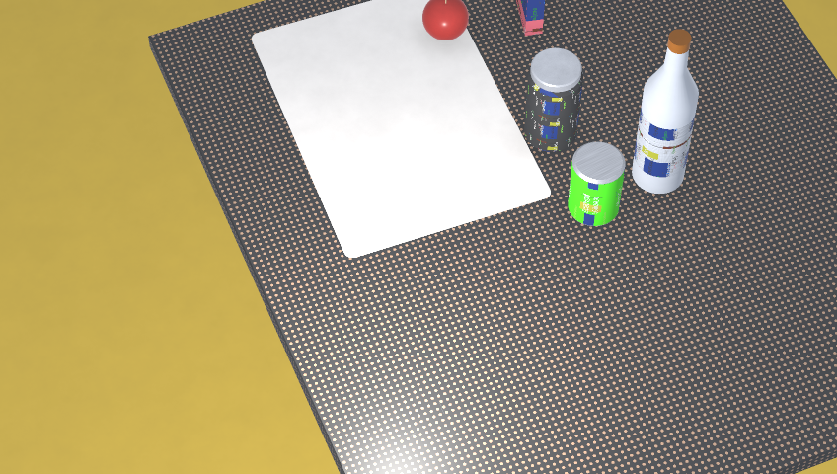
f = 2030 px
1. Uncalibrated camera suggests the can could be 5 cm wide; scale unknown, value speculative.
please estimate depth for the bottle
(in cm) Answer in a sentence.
The camera is 280 cm from the bottle.
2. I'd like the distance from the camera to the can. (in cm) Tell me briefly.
Roughly 282 cm from the viewpoint.
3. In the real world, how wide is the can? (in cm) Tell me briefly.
Around 7 cm, I'd say.
